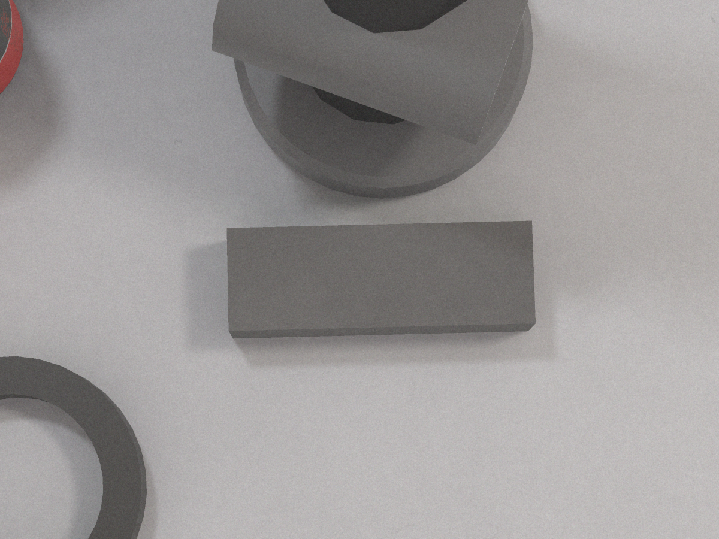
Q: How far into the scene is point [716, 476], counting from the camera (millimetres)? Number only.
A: 875
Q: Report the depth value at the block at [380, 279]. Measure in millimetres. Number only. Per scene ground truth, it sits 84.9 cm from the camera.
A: 849
